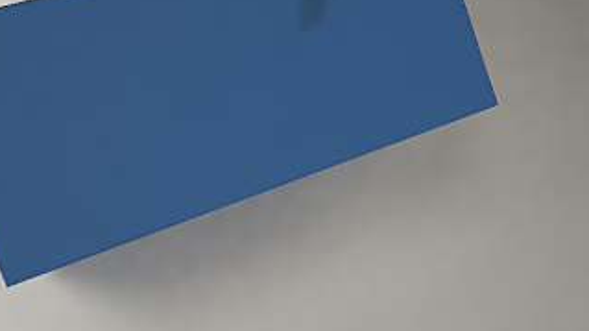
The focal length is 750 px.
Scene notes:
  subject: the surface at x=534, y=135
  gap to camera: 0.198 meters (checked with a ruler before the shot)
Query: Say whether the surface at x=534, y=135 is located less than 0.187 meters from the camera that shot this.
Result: no
